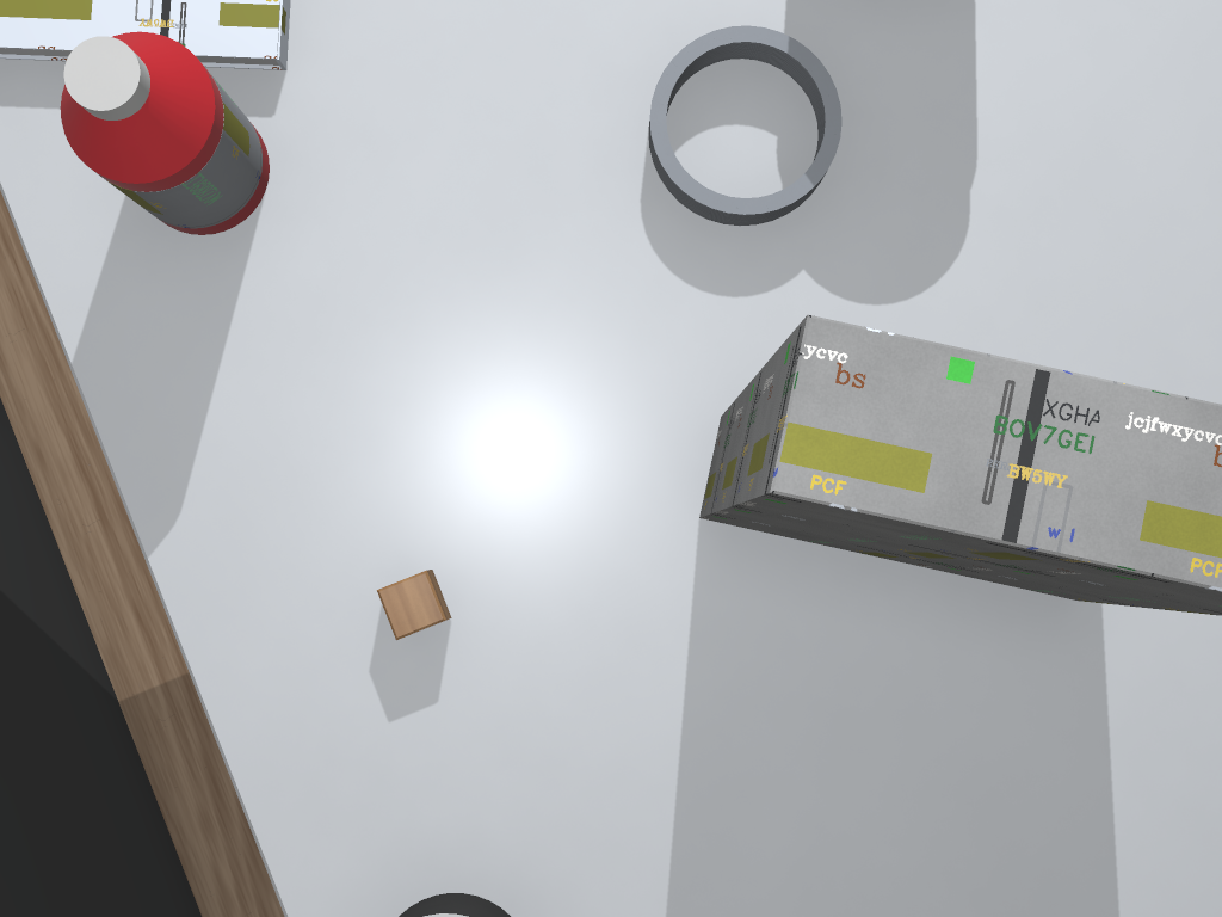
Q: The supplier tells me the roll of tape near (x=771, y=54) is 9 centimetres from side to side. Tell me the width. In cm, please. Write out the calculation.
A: Actual size ≈ 9.0 cm (as stated)
Answer: 9.0 cm
